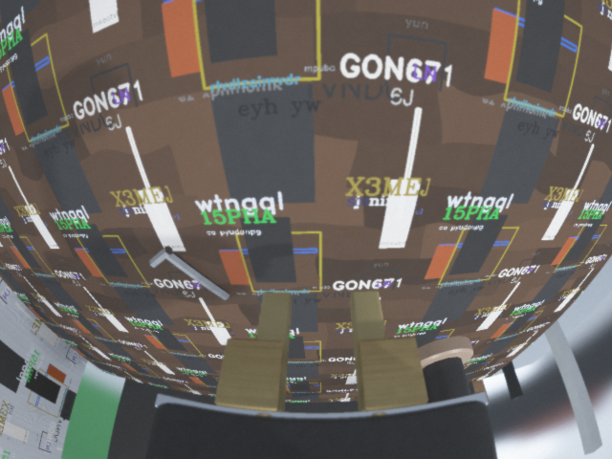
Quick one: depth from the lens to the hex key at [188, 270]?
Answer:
roughly 18.4 cm
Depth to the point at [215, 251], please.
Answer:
roughly 17.9 cm
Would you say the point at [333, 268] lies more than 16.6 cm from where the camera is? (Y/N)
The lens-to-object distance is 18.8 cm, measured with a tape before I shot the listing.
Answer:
Y
